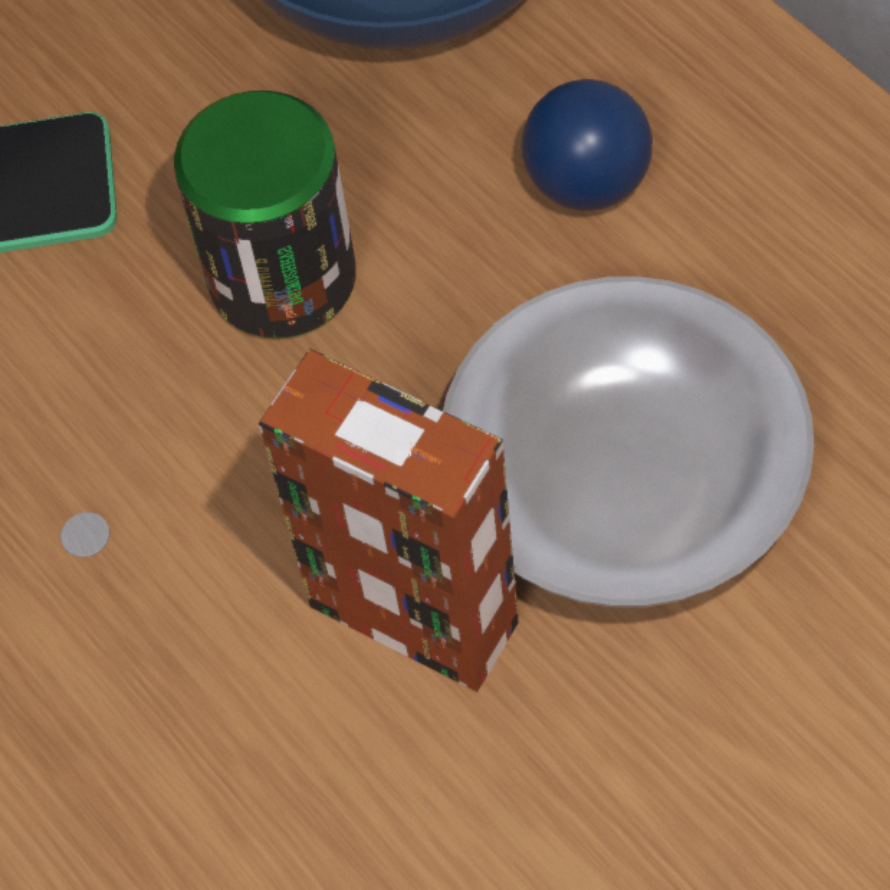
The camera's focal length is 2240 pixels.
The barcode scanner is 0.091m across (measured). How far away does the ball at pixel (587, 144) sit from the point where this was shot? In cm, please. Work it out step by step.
True span ~ 6.3 cm
Opposite edges: (522, 145), (652, 145)
Apparent span = 652 - 522 = 130 px
Distance from the camera = focal length * true span / apparent span = 2240 * 6.3 / 130 = 108.6 cm
